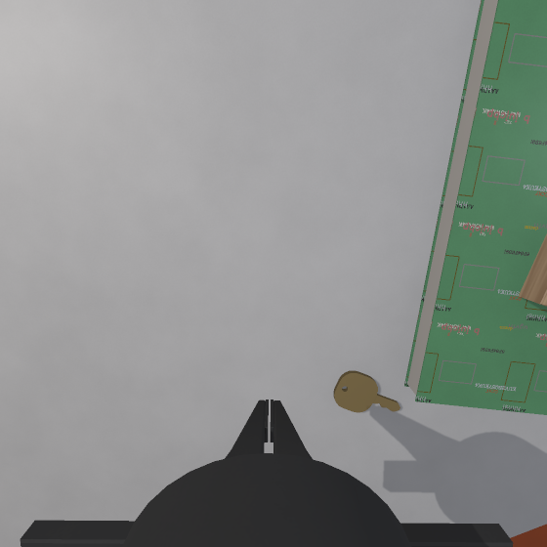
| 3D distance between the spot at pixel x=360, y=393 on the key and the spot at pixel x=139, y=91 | 9.3 in |
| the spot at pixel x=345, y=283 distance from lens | 8.8 in |
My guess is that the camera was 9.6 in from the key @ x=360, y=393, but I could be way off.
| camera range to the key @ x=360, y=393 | 9.3 in |
